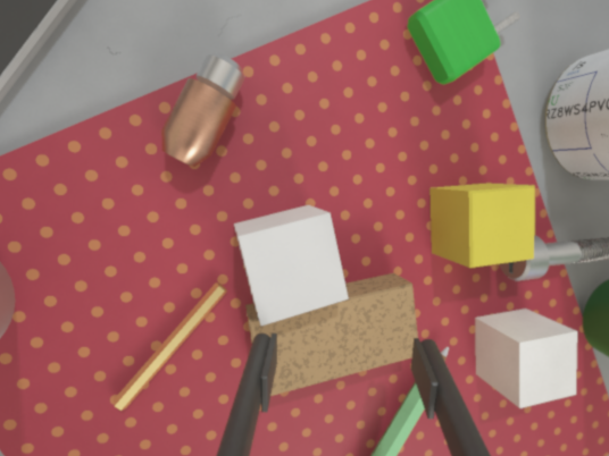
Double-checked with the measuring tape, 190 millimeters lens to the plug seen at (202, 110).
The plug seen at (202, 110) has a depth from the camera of 190 millimeters.
